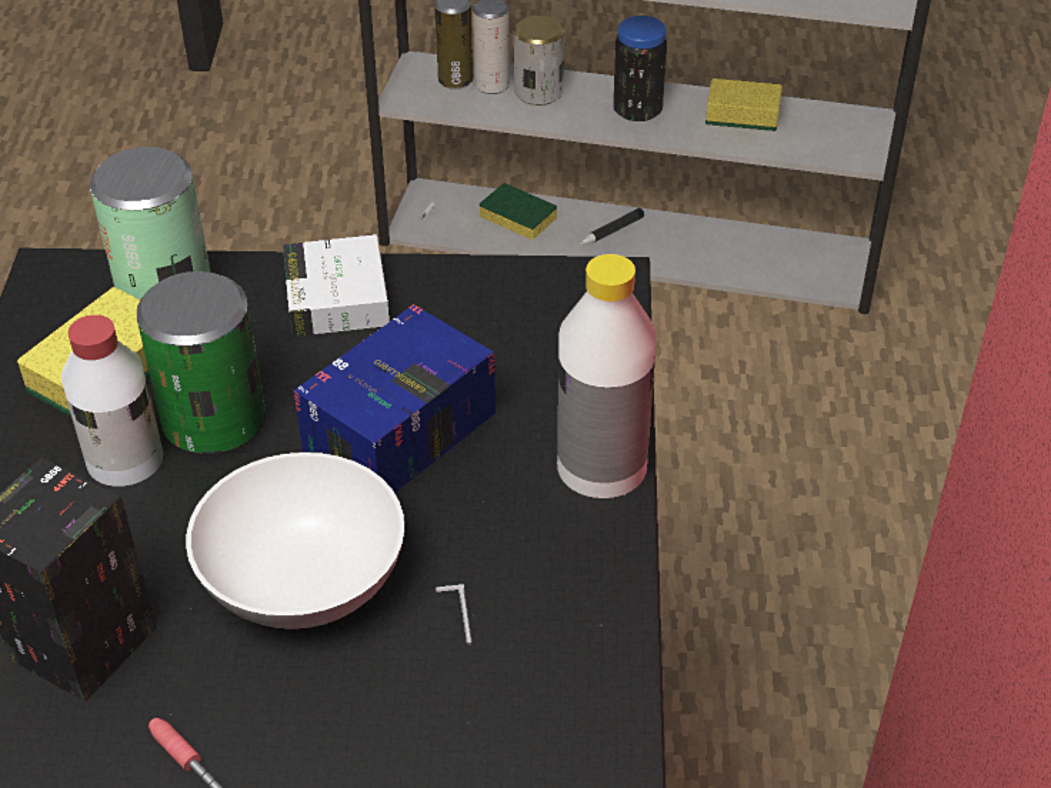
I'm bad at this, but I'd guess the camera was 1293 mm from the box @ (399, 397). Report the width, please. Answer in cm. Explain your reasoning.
Distance ≈ 113.0 cm
Endpoints: (328, 453), (475, 340)
Size in the image = √((475 - 328)² + (453 - 340)²) = 185 px
Focal length ≈ 1650 px
Real size = distance · size in the image / focal length = 113.0 · 185 / 1650 = 12.7 cm
